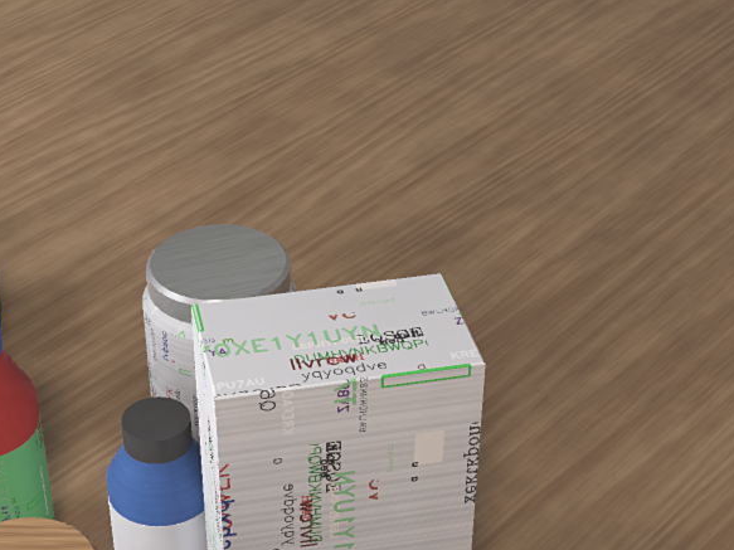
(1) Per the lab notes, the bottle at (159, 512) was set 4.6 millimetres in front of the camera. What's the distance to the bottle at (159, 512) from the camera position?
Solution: That 4.6 millimetres doesn't fit this picture. I'd estimate 672 millimetres.
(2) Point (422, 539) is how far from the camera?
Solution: 638 millimetres.
